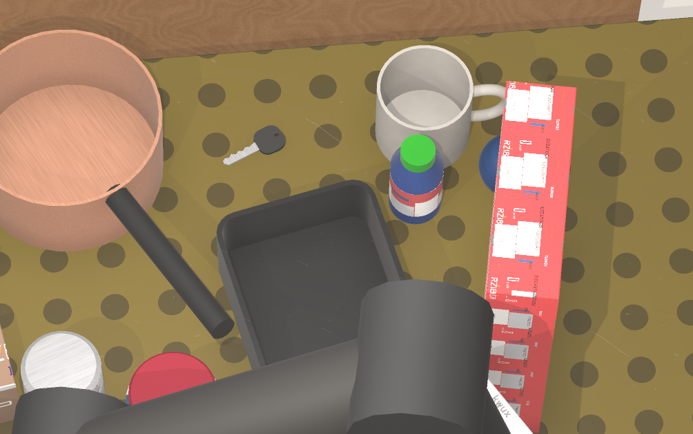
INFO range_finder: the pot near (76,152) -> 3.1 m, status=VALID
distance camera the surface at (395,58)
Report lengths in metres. 3.1
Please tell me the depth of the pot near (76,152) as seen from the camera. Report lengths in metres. 3.1
